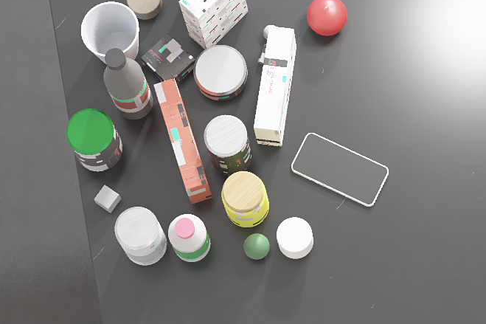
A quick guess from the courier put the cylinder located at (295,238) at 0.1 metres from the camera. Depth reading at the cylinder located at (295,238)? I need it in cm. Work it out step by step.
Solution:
Physical size ≈ 5.3 cm
Edge pixels: (278, 241), (312, 234)
Size in the image = √((312 − 278)² + (241 − 234)²) = 35 px
Focal length ≈ 1920 px
Depth = focal length × physical size / size in the image = 1920 × 5.3 / 35 = 290.7 cm
